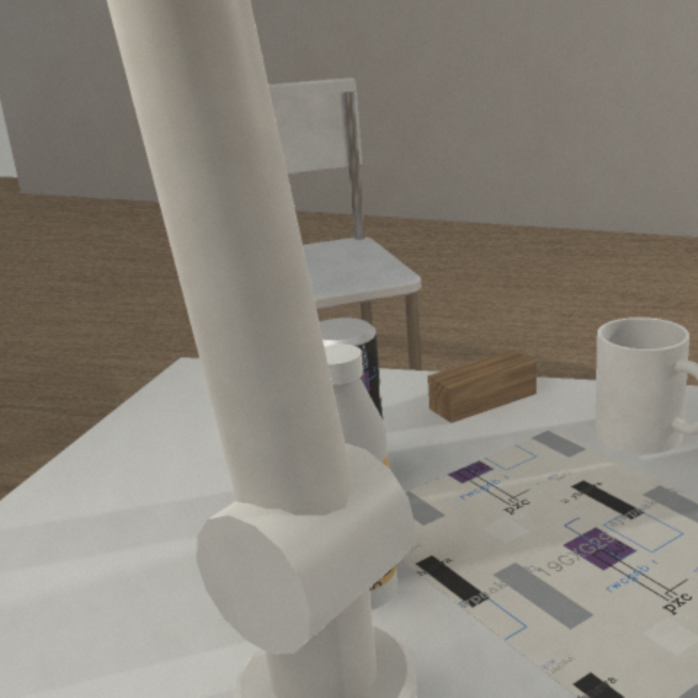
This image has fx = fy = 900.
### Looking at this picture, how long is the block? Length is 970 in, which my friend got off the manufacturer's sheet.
I think there's been a mix-up: it looks like 4.1 in, not 970 in.

